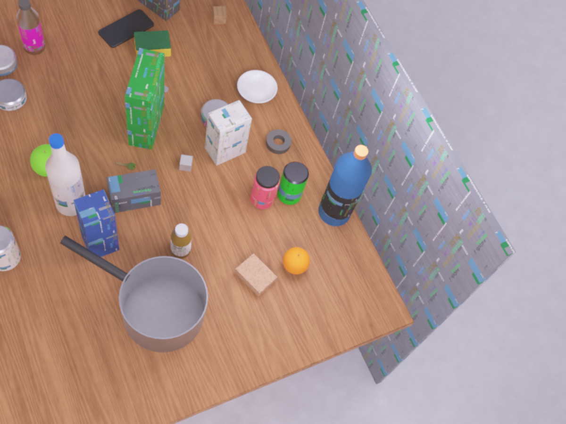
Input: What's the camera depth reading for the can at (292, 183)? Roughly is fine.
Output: 1.9 m.
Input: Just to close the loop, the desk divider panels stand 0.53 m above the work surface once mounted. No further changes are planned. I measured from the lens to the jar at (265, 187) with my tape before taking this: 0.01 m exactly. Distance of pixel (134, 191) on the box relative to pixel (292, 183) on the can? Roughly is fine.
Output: 0.4 m.
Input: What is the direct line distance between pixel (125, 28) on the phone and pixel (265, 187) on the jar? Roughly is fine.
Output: 0.7 m.
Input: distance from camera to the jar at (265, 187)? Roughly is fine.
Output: I think there's been a mix-up: it looks like 1.9 m, not 0.01 m.
